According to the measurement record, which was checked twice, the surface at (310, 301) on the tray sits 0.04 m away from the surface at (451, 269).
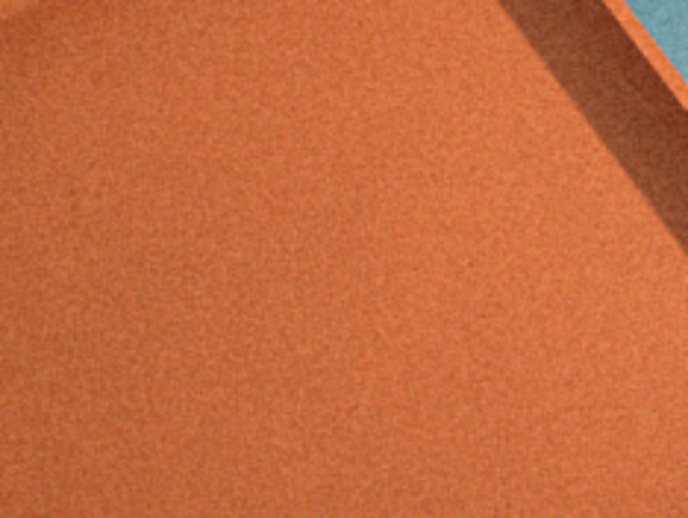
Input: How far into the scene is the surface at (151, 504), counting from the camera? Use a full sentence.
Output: Relative to the camera, the surface at (151, 504) sits at a depth of 0.268 m.
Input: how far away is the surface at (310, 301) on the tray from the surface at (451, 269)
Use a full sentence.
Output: In the real scene, the surface at (310, 301) on the tray and the surface at (451, 269) are separated by 0.04 m, point to point.
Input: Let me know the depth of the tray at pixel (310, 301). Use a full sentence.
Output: Along the camera's viewing axis, the tray at pixel (310, 301) is 0.284 m out.
